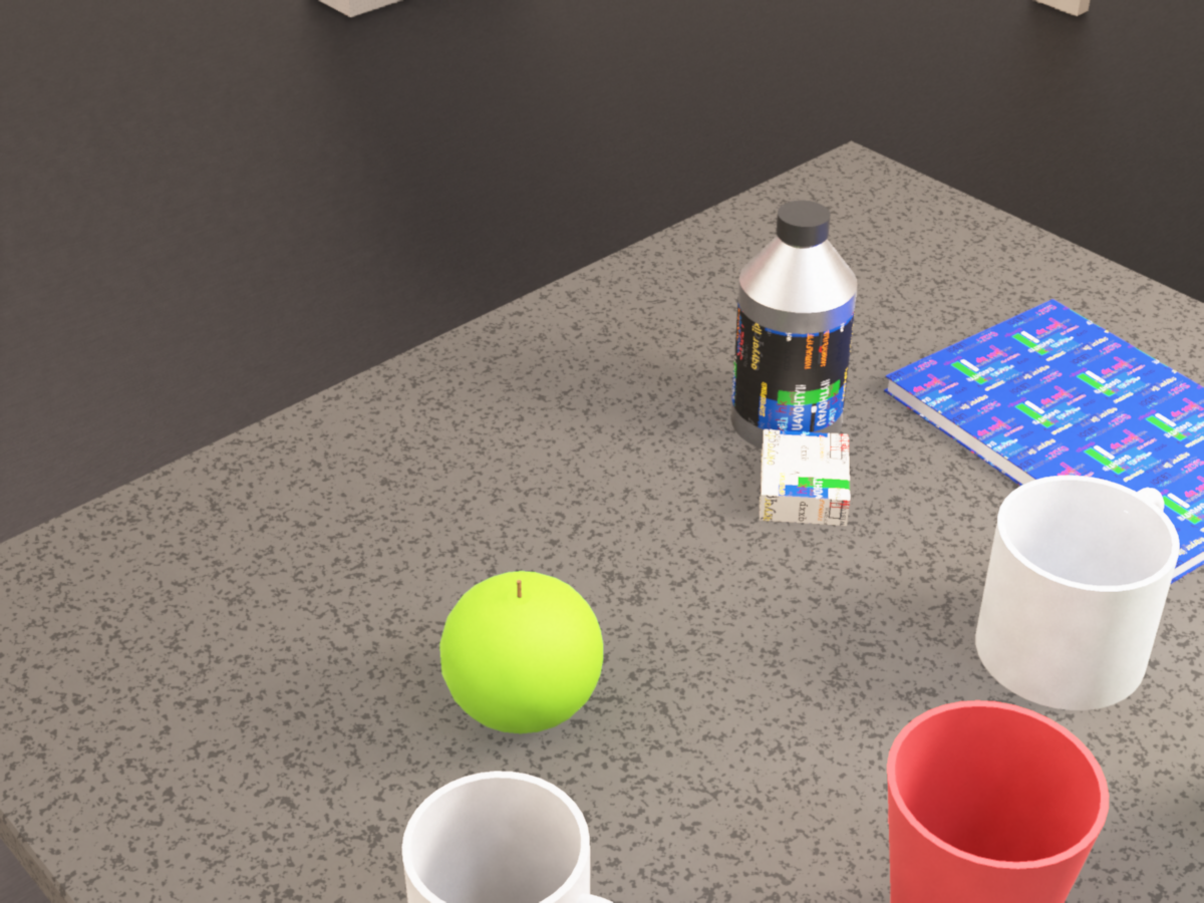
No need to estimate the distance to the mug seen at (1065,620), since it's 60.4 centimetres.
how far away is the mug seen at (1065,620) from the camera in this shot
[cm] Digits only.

60.4

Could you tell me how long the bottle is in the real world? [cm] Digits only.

10.2

